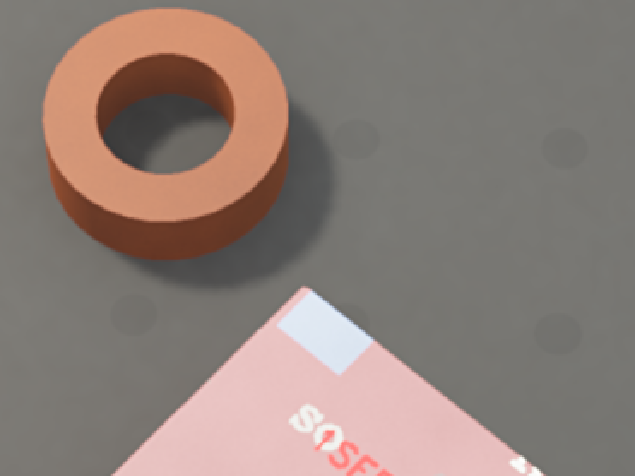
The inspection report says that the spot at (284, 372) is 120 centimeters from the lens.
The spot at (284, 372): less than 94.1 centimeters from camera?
no
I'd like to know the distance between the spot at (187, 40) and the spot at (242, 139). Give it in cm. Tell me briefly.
Straight line: 3.3 centimeters.
